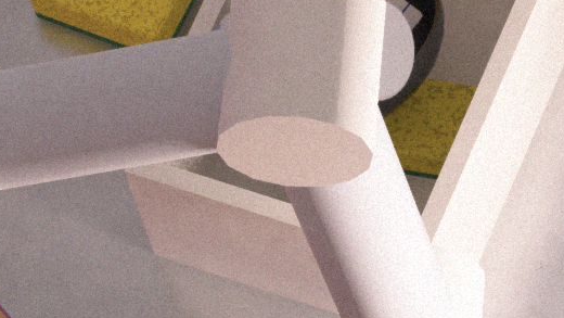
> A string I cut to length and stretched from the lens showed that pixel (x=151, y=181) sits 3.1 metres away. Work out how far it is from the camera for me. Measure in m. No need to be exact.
3.1 metres
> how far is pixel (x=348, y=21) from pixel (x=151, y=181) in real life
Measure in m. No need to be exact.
0.5 metres
